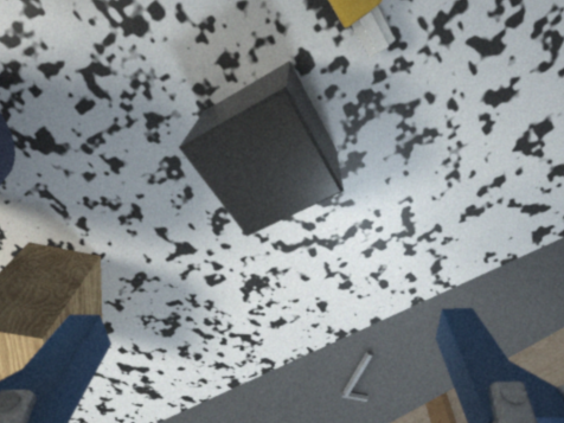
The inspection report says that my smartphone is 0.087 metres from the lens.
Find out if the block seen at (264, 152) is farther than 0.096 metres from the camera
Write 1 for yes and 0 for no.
1
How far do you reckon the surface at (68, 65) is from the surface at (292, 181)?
0.112 metres.
